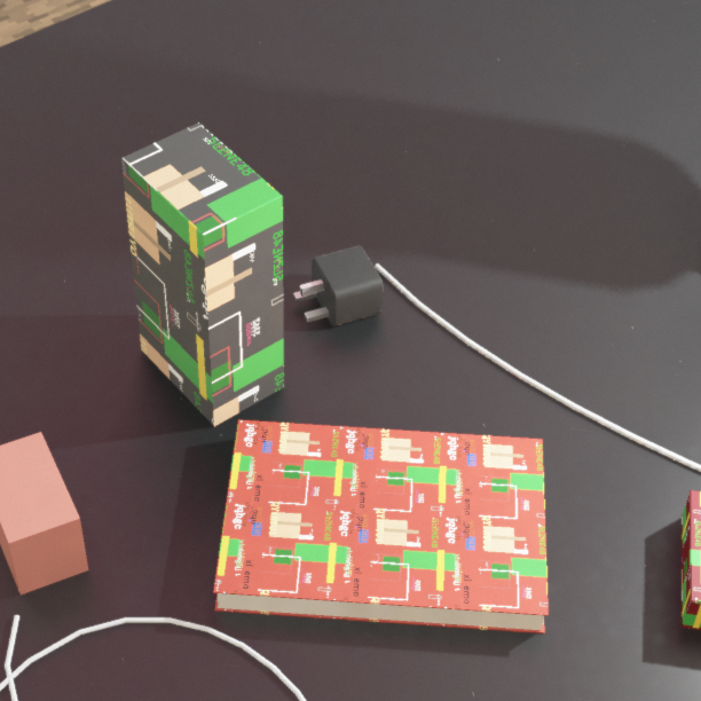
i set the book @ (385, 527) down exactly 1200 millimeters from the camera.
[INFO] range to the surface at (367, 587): 1161 millimeters.
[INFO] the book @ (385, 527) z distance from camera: 1200 millimeters.
